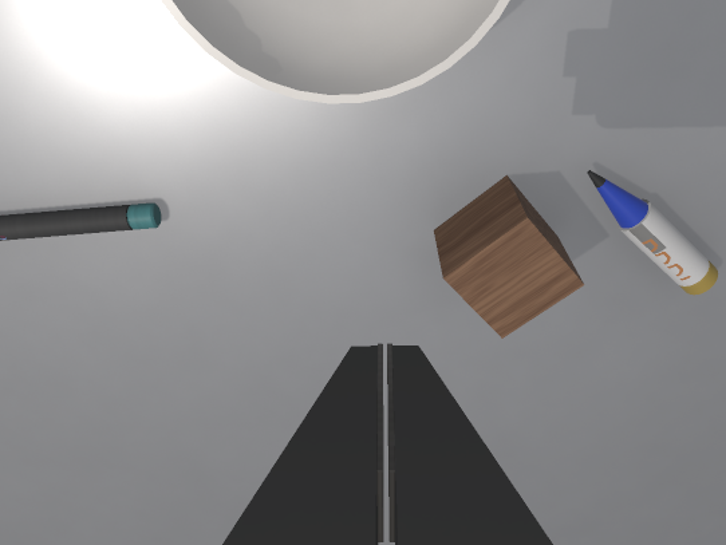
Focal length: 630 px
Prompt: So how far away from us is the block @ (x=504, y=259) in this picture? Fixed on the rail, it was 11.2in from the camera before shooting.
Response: 11.2in

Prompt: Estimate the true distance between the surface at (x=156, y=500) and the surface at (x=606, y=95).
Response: 15.2in

